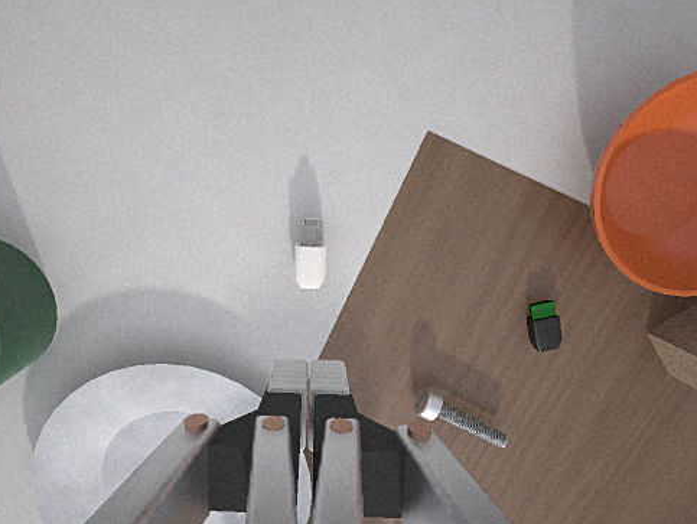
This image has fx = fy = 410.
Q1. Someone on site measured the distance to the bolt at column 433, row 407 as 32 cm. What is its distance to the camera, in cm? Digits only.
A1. 32

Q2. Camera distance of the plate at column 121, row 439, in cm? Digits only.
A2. 32.3

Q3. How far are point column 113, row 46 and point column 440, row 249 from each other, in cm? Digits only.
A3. 27

